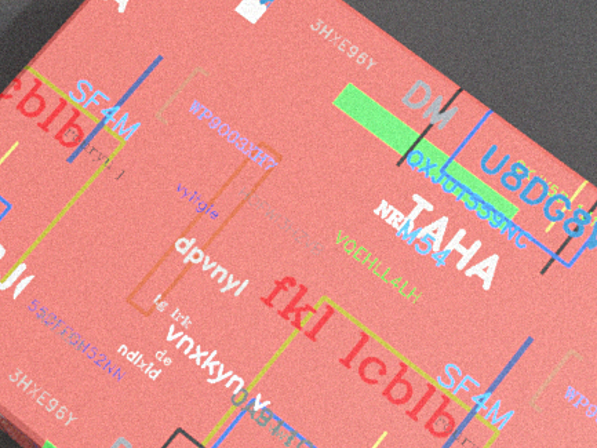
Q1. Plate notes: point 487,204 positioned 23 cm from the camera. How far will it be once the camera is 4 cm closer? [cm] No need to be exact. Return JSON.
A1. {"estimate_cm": 19}

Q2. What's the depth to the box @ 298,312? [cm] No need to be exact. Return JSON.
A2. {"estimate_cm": 23}

